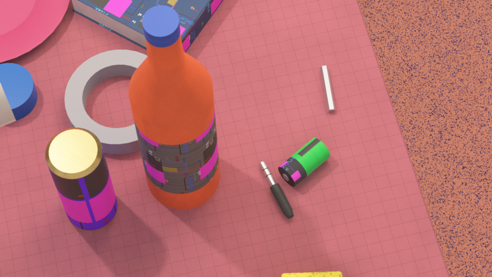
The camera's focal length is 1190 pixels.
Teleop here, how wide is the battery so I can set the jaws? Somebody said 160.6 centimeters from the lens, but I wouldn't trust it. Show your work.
Distance from the camera: about 121.1 cm
Edge pixels: (296, 152), (312, 171)
Span in pixels = sqrt((312 - 296)^2 + (171 - 152)^2) = 25 px
Physical span = distance from the camera * span in pixels / focal length = 121.1 * 25 / 1190 = 2.5 cm
